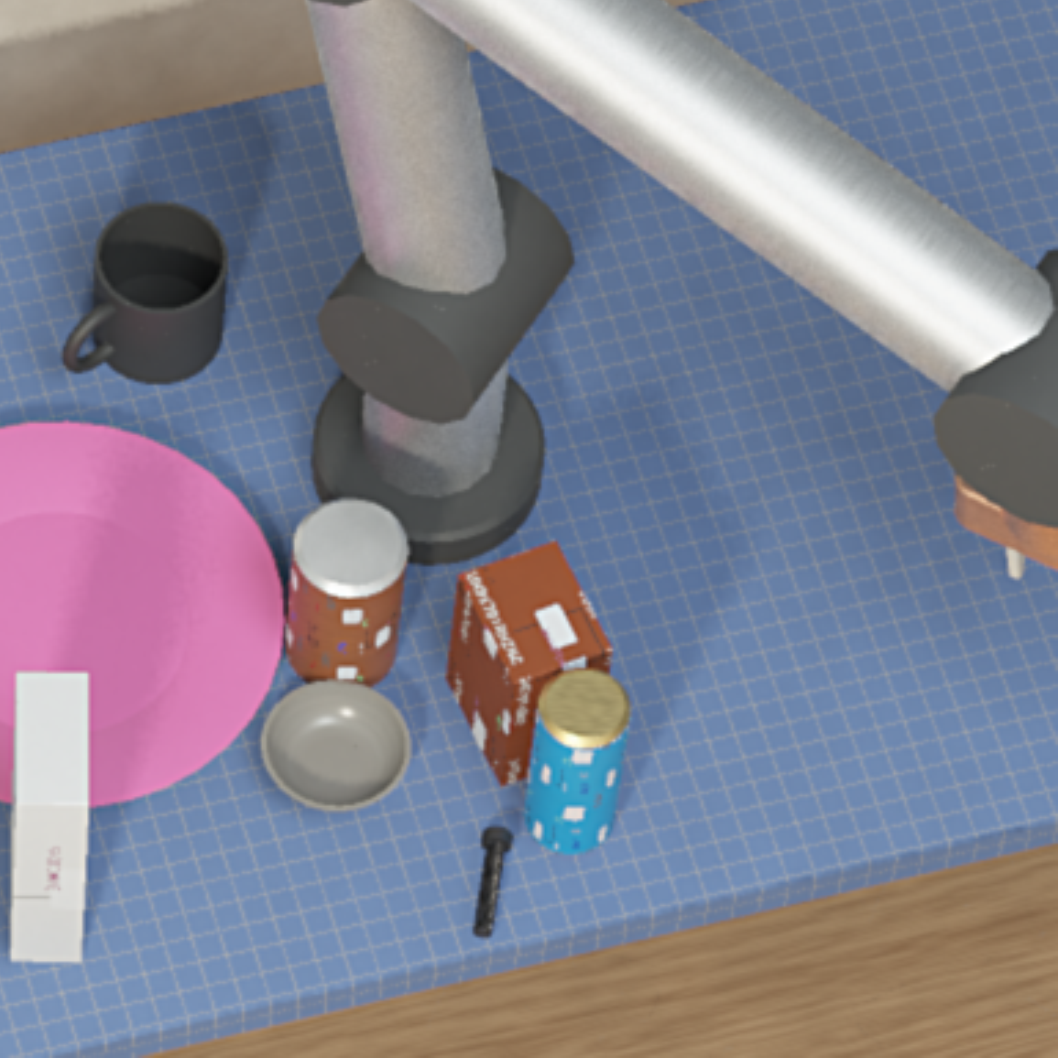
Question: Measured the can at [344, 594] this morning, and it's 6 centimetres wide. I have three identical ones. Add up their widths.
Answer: 18 centimetres.

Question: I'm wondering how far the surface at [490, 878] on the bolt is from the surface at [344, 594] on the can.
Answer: 18 centimetres.

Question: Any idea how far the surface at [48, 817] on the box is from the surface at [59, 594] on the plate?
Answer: 28 centimetres.

